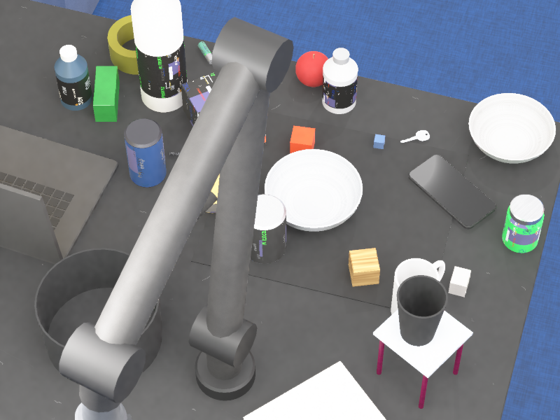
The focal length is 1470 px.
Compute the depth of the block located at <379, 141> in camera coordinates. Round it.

The z-distance from the camera to the block located at <379, 141> is 2.7 m.

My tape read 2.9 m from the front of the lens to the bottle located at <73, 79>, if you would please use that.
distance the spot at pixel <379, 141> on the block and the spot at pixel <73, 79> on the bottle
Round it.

Measured in 3D, the distance from the spot at pixel <379, 141> on the block to the spot at pixel <73, 79> on the bottle is 0.6 m.

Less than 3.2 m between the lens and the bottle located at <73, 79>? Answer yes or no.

yes

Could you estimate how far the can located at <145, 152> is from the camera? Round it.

Relative to the camera, the can located at <145, 152> sits at a depth of 2.8 m.

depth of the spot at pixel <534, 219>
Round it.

Along the camera's viewing axis, the spot at pixel <534, 219> is 2.7 m out.

